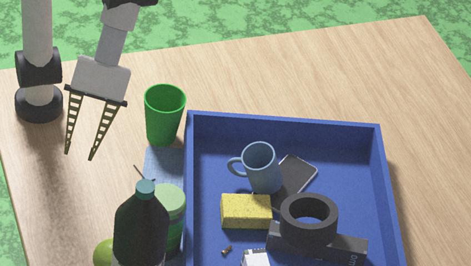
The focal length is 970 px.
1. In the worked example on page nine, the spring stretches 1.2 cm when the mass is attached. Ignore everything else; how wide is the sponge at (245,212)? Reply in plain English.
It's about 7 cm across.
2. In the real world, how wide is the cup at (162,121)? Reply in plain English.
7 cm wide.
